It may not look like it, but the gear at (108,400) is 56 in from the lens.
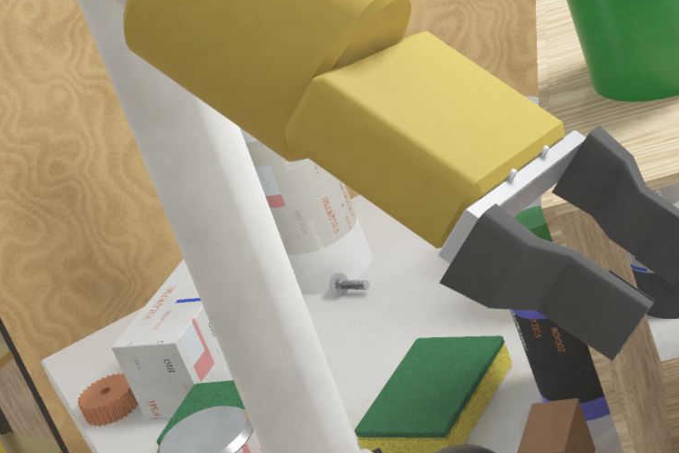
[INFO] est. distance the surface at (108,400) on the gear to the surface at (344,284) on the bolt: 8.8 in.
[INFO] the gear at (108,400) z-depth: 56 in.
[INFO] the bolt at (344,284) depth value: 57.9 in.
